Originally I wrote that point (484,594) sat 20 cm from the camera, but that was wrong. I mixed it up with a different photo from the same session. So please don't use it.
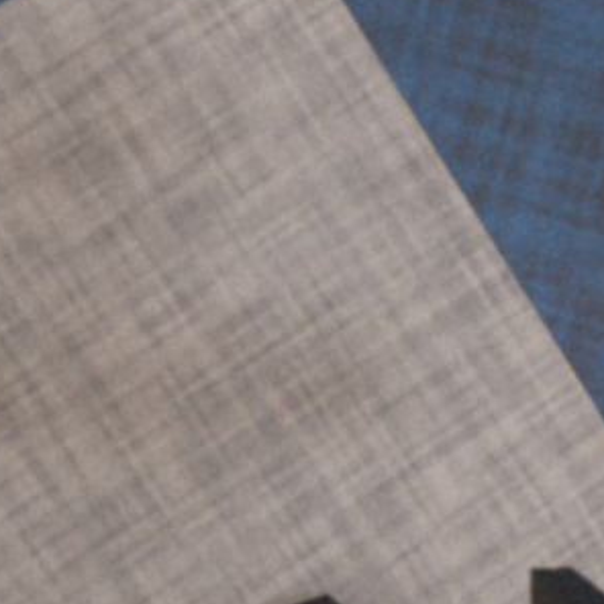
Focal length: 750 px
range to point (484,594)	22.4 cm
